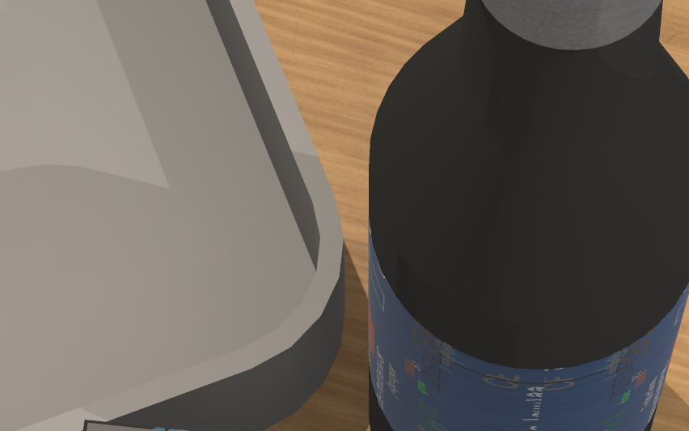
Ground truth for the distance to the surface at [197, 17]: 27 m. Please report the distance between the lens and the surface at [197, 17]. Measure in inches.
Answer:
It looks closer to 26.6 inches, so I'd double-check that 27 m.
